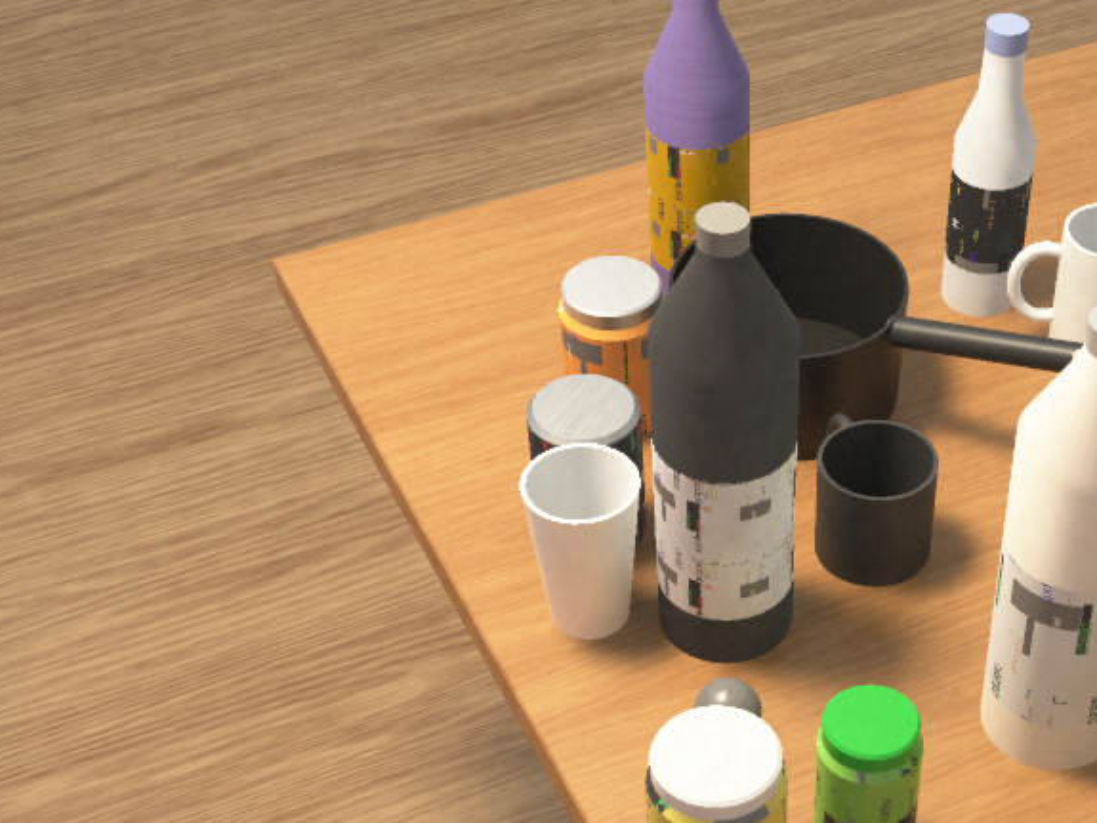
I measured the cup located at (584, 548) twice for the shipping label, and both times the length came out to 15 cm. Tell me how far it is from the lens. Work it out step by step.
True size ≈ 15.0 cm (from the question)
Edges: (579, 443), (579, 636)
Apparent size = 636 − 443 = 193 px
Focal length ≈ 2000 px
Depth = focal length × true size / apparent size = 2000 × 15.0 / 193 = 155.4 cm
